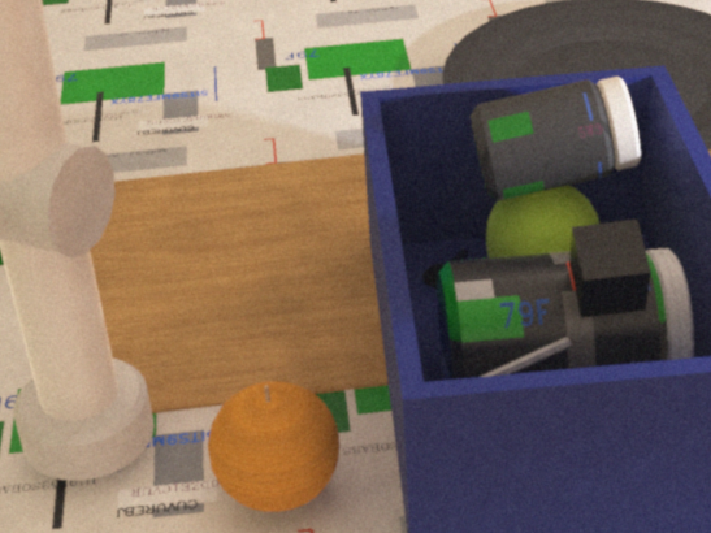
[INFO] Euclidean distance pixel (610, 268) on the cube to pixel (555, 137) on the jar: 11.9 centimetres
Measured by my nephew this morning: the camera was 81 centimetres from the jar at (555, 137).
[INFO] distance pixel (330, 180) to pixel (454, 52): 18.3 centimetres
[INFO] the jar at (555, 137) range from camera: 81 centimetres
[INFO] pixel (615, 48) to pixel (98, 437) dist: 58 centimetres
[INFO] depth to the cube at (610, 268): 72.5 centimetres
